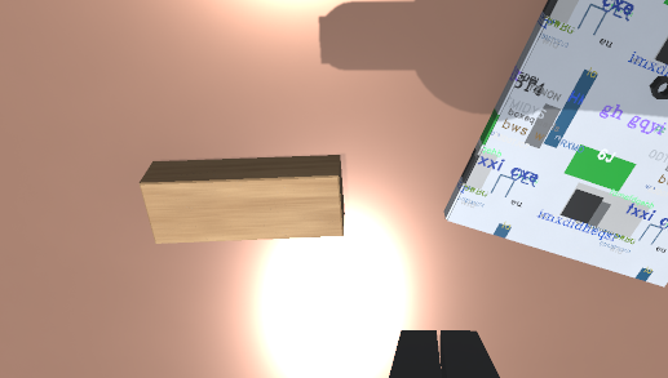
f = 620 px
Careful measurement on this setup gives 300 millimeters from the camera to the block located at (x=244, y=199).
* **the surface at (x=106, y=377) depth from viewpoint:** 396 millimeters
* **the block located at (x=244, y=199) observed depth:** 300 millimeters
